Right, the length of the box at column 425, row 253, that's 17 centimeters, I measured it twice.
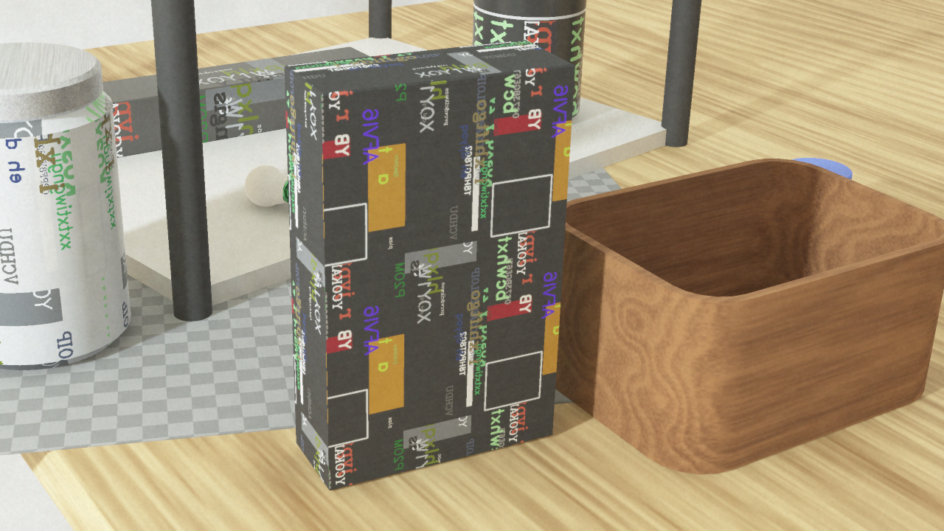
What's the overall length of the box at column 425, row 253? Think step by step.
Physical span = 17.0 cm, as given
There's nothing to calculate: the length is 17.0 cm.
